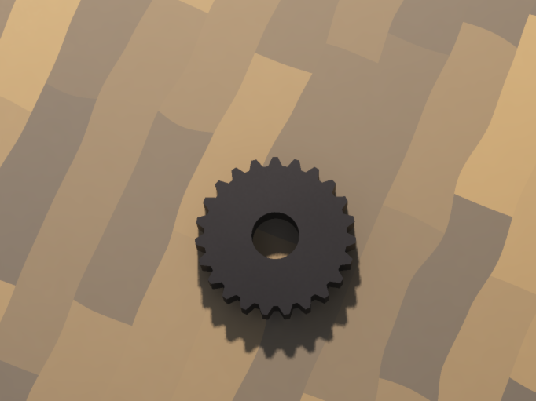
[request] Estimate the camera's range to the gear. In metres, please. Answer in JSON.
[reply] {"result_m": 0.553}
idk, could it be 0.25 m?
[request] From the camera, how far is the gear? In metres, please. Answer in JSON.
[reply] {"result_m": 0.553}
